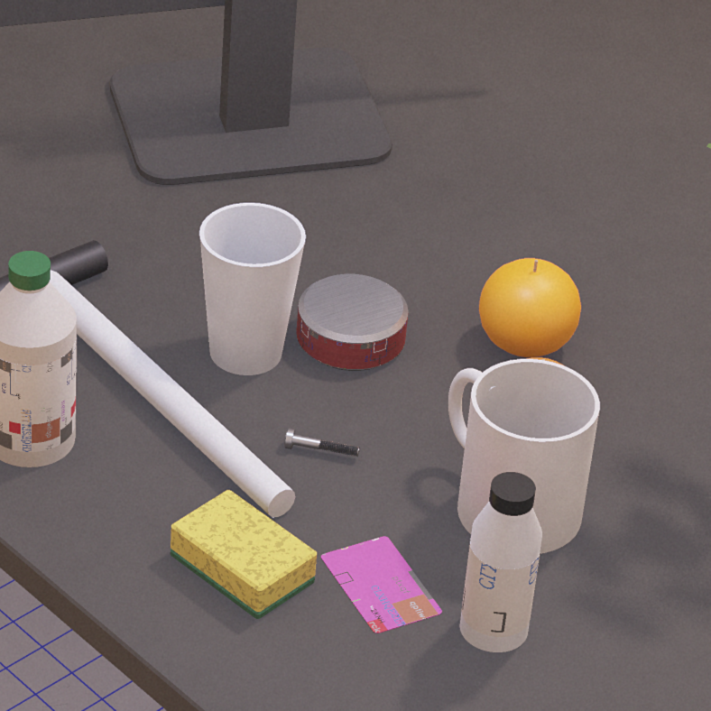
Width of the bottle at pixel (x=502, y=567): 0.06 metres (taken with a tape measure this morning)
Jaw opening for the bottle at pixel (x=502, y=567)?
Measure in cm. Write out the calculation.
Physical size ≈ 6.0 cm (from the question)
There's nothing to calculate: the width is 6.0 cm.
